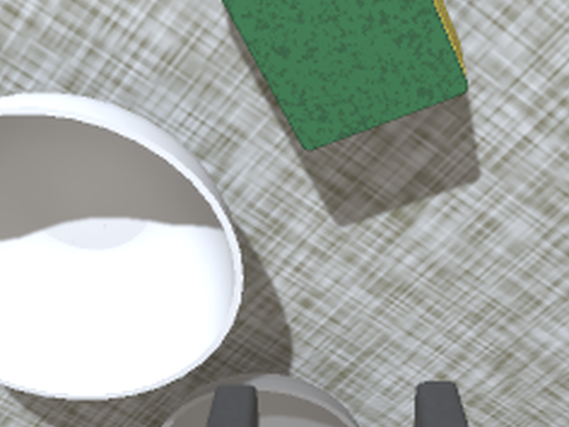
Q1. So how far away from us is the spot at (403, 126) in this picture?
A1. 39.4cm.

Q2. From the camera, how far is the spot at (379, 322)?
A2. 45.5cm.

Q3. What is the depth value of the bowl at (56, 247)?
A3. 43.6cm.

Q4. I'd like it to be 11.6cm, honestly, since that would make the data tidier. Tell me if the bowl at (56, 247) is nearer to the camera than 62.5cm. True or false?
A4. True.

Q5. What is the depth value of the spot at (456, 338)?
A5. 45.9cm.

